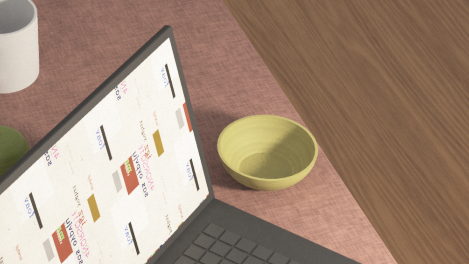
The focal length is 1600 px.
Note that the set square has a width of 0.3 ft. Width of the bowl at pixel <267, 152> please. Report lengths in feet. 0.3 ft.
